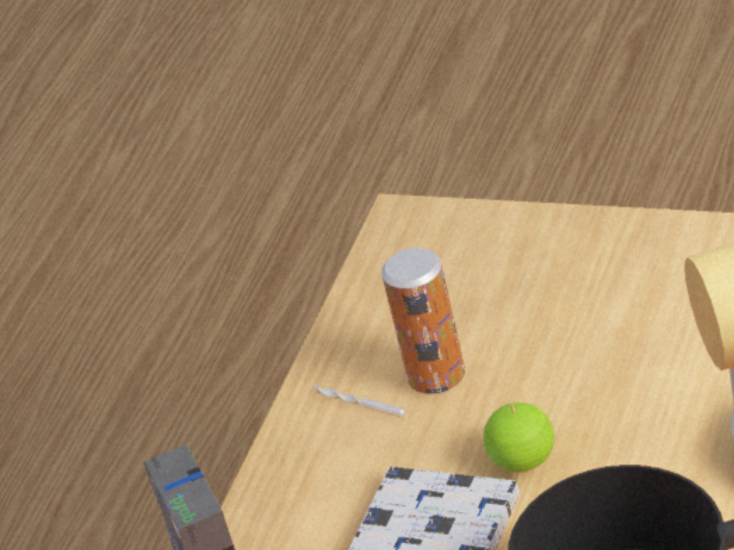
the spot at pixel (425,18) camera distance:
13 ft.
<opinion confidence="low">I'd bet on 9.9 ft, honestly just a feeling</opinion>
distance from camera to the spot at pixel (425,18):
13 ft.
